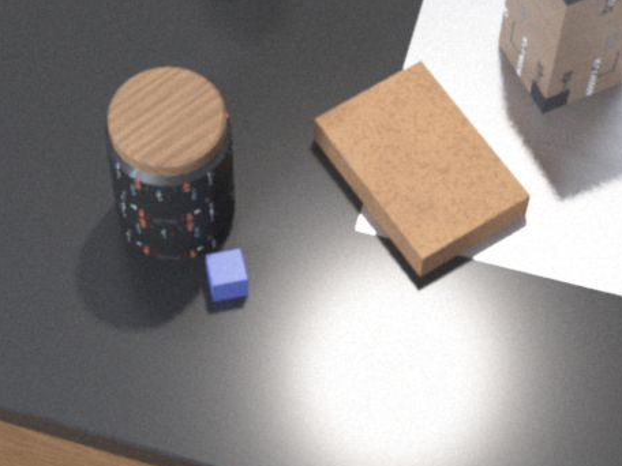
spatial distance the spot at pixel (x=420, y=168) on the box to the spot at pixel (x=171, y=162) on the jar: 0.199 m
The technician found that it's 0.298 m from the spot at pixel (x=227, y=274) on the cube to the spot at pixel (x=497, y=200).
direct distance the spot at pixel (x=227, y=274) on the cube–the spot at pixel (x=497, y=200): 0.298 m
